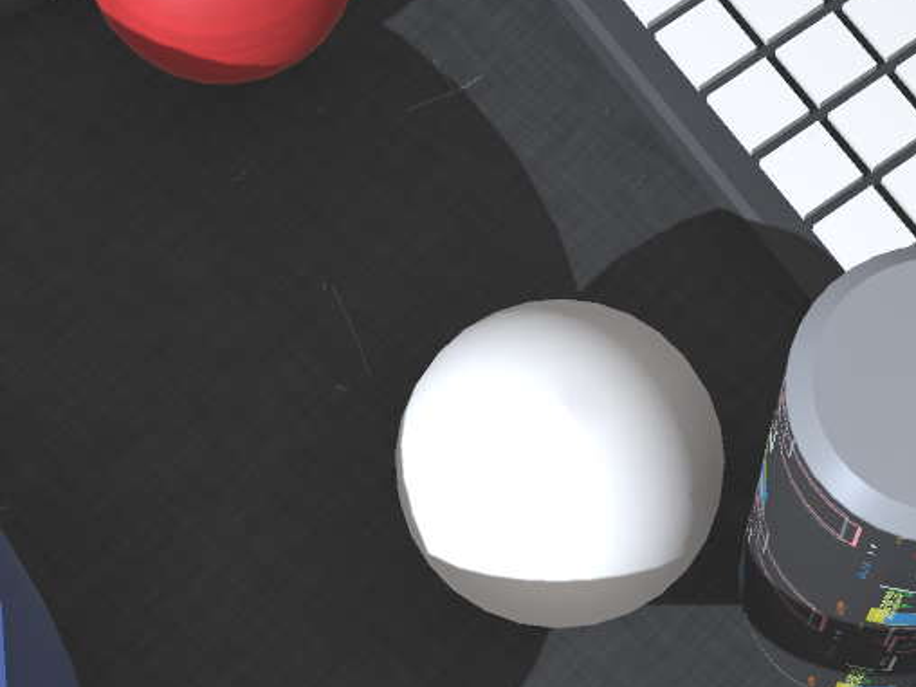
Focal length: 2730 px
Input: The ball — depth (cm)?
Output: around 52.1 cm
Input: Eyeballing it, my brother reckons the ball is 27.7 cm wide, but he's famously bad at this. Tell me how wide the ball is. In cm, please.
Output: around 6.5 cm
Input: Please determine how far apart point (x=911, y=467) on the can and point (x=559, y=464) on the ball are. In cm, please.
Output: around 9.2 cm
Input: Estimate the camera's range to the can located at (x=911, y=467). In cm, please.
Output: around 45 cm
